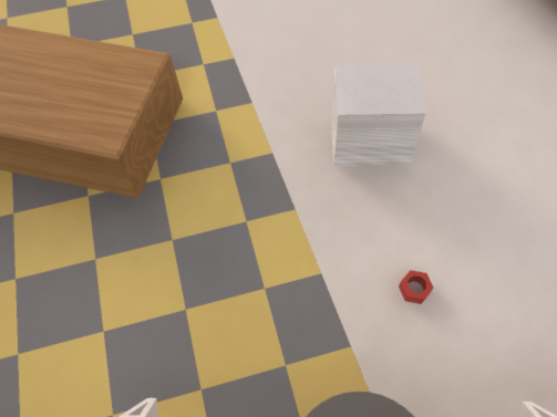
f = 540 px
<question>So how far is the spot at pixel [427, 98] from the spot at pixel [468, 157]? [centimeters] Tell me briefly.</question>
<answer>roughly 3.3 cm</answer>
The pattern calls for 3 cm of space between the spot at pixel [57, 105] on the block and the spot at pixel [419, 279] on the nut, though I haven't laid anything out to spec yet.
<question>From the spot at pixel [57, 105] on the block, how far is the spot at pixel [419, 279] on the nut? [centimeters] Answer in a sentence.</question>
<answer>The distance is about 14.1 cm.</answer>
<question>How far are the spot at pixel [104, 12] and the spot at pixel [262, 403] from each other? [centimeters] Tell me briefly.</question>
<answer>Looks like 19.6 cm.</answer>
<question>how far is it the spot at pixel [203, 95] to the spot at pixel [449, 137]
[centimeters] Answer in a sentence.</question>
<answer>That's roughly 10.4 cm.</answer>
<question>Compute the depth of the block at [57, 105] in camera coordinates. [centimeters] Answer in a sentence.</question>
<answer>I'd estimate 19.5 cm.</answer>
